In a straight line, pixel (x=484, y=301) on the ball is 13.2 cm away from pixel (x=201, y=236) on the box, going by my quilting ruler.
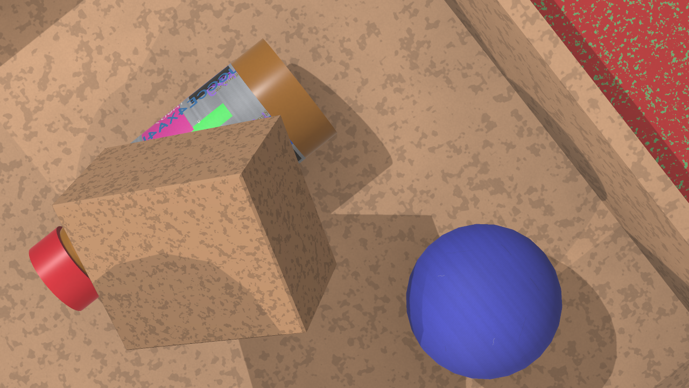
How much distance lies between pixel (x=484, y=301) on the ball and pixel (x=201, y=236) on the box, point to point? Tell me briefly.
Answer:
Straight-line distance, pixel (x=484, y=301) on the ball to pixel (x=201, y=236) on the box: 13.2 cm.
